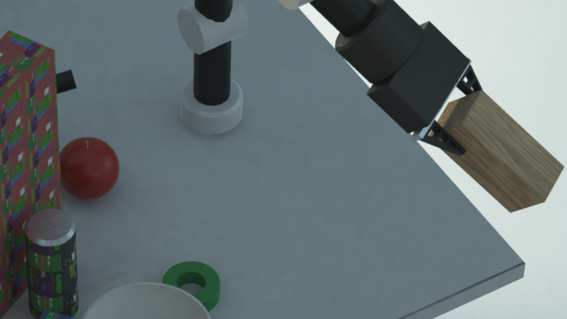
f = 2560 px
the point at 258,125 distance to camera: 2.98 m
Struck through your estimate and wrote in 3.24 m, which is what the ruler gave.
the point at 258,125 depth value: 3.24 m
